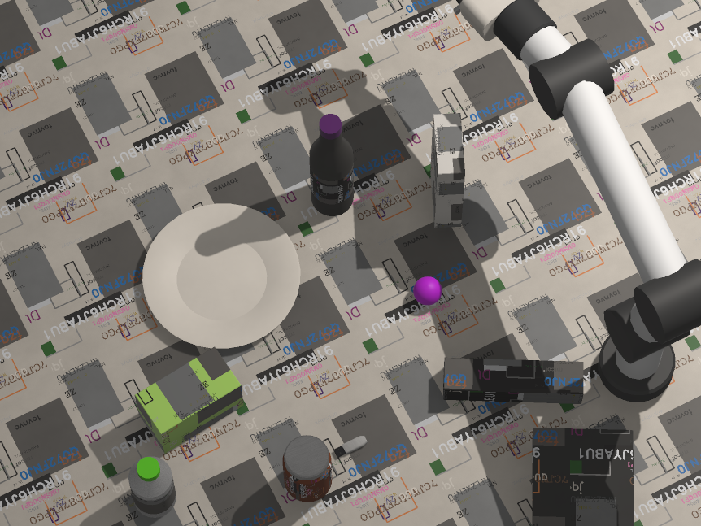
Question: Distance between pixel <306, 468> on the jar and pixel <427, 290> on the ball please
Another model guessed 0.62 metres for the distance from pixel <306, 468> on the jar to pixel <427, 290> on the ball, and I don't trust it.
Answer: 0.33 metres

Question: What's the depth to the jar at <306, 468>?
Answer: 3.51 metres

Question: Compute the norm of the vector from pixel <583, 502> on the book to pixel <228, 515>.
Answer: 0.48 metres

